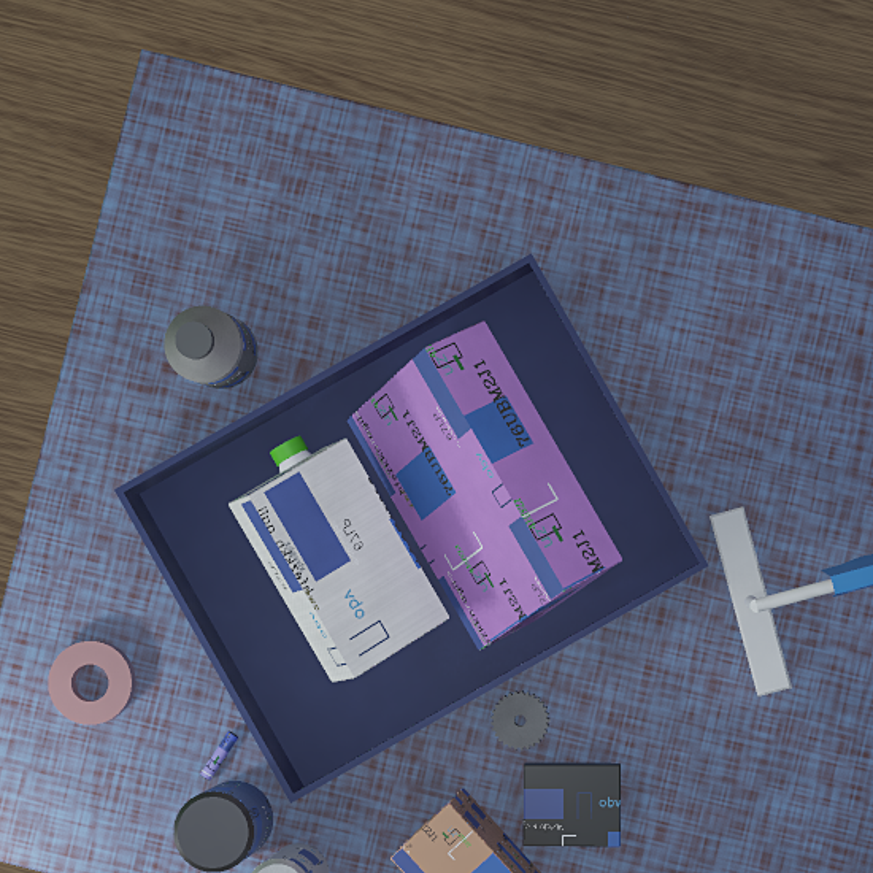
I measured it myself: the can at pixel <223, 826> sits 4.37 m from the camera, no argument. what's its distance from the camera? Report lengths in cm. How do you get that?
Depth = 437.0 cm (from the question)
So the depth is 437.0 cm.
